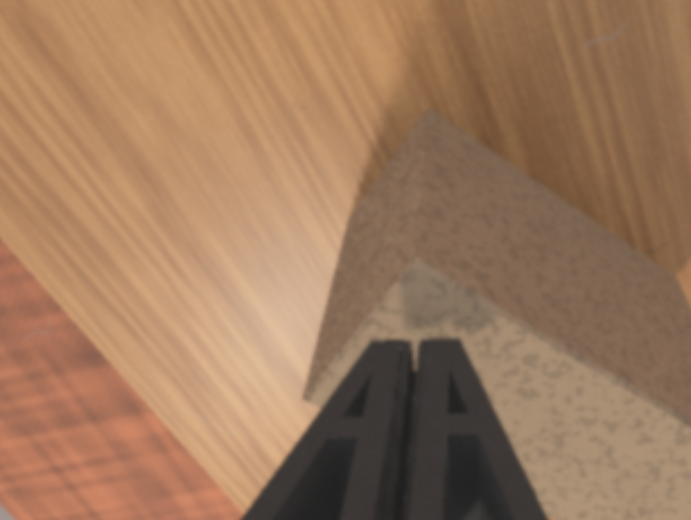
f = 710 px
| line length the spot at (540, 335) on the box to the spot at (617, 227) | 69 mm |
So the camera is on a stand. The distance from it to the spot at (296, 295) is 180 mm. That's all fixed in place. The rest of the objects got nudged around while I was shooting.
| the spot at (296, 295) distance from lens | 180 mm |
